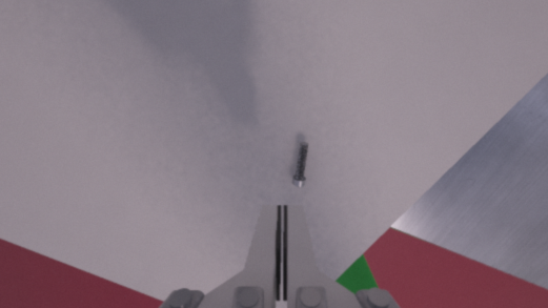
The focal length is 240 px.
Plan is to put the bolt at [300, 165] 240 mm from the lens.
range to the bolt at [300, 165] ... 134 mm
